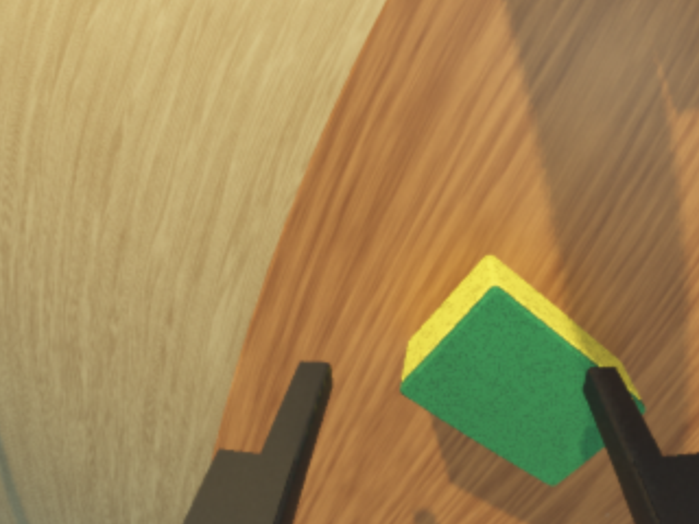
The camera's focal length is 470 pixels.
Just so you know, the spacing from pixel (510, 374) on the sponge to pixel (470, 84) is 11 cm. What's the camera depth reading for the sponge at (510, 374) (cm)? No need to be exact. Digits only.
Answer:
16
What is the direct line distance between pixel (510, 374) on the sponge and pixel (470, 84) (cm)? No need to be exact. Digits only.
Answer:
11
